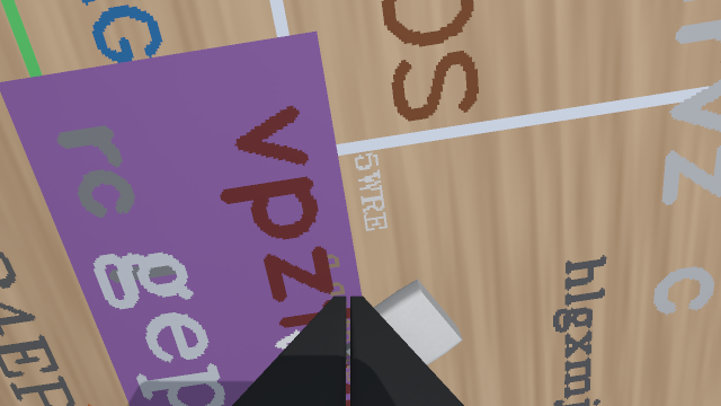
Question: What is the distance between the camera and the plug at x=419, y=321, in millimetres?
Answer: 108 mm

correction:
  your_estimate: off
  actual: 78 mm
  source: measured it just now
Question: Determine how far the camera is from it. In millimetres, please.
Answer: 78 mm

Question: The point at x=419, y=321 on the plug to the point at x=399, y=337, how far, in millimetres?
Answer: 26 mm

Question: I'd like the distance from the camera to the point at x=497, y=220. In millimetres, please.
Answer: 78 mm

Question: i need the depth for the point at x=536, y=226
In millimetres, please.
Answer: 79 mm

